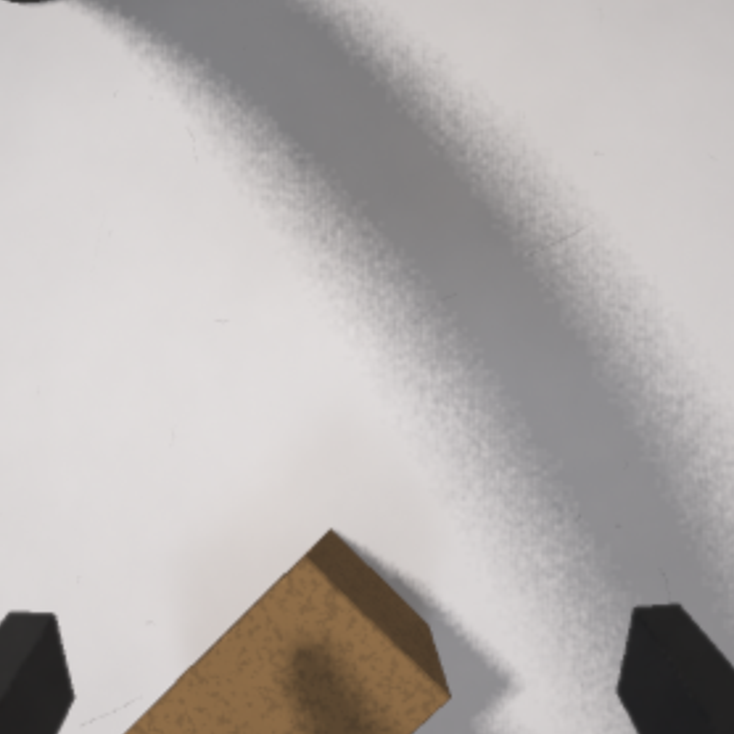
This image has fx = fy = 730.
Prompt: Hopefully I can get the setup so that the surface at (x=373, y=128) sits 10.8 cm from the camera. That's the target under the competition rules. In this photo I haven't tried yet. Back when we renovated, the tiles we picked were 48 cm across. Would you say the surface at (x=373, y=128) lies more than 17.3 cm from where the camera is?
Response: Yep

